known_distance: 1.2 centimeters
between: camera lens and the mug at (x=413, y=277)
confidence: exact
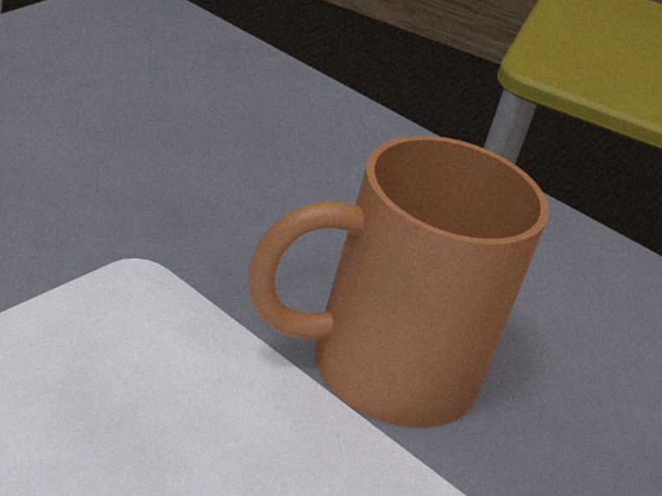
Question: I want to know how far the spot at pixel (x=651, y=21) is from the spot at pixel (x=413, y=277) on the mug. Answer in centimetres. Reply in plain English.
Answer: Approximately 144.2 centimeters.

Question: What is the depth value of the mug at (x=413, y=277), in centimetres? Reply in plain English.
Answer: It looks closer to 43.6 centimeters, so I'd double-check that 1.2 centimeters.

